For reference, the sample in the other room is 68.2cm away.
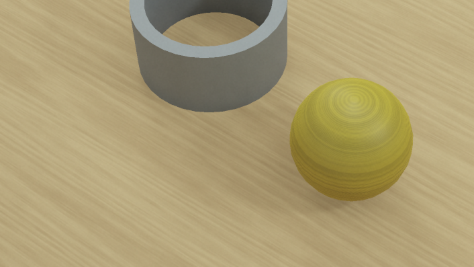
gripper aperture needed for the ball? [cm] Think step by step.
Distance ≈ 52.1 cm
Endpoints: (290, 139), (412, 139)
Size in pixels = 412 − 290 = 122 px
Focal length ≈ 990 px
Real size = distance × size in pixels / focal length = 52.1 × 122 / 990 = 6.4 cm
